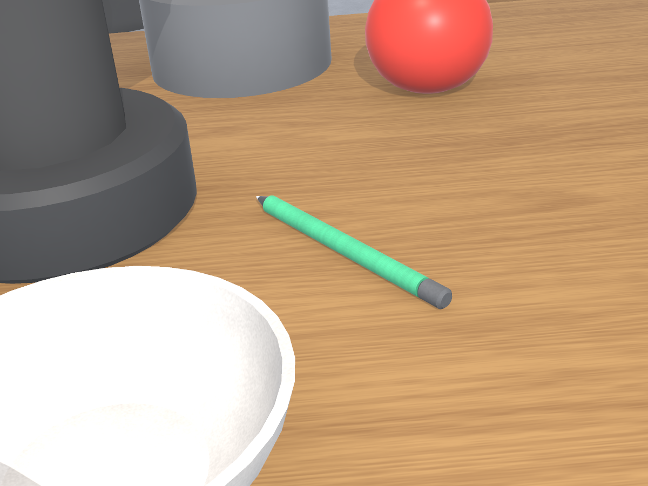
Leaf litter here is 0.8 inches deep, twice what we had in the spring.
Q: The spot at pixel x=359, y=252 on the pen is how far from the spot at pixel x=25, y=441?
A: Roughly 4.8 inches.
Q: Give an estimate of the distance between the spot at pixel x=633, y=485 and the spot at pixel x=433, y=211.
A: Roughly 5.6 inches.
